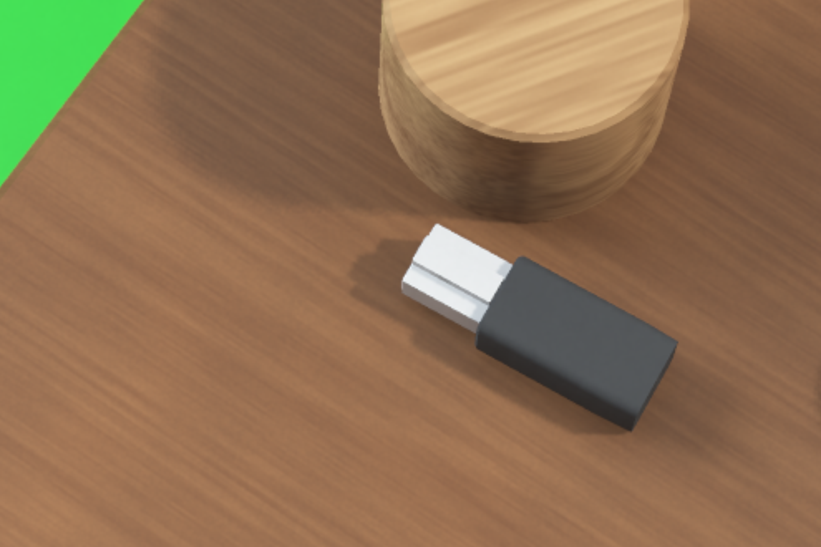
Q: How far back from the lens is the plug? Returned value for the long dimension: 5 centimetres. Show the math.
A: Physical size = 5.0 cm (as stated)
Edges: (414, 256), (656, 387)
Size in pixels = sqrt((656 - 414)**2 + (387 - 256)**2) = 275 px
Focal length ~ 3380 px
Depth = focal length * physical size / size in pixels = 3380 * 5.0 / 275 = 61.5 cm
